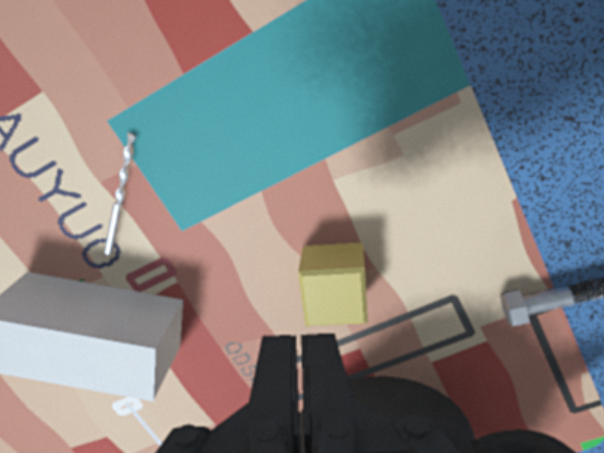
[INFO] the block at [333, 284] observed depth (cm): 17.9
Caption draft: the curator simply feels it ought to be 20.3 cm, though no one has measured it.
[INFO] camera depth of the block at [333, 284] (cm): 17.9
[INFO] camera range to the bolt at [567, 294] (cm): 18.8
